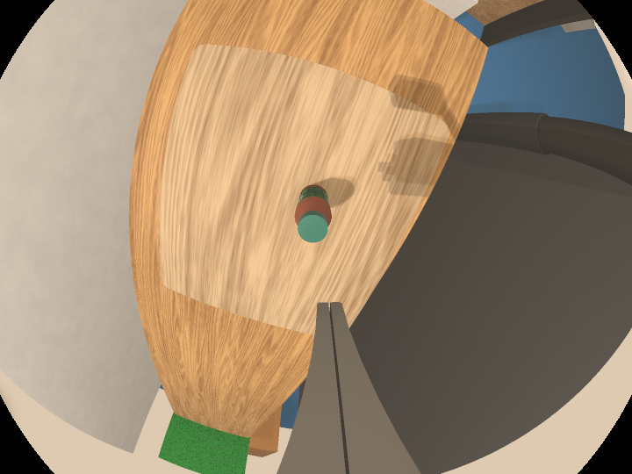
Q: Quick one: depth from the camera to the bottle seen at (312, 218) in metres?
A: About 0.212 meters.
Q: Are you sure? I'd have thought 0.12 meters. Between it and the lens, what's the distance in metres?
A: Approximately 0.212 meters.
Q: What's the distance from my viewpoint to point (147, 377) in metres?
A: That's 0.808 meters.
